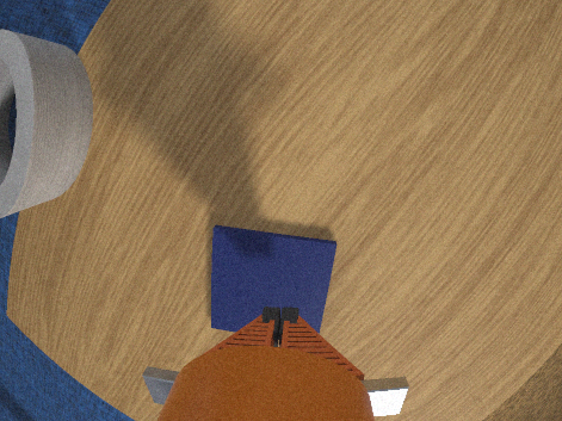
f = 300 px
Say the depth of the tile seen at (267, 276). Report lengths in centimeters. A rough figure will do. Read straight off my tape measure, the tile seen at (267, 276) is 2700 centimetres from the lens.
That 2700 centimetres doesn't fit this picture. I'd estimate 16 centimetres.
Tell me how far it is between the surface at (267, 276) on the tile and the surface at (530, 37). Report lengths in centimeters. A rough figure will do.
21 centimetres
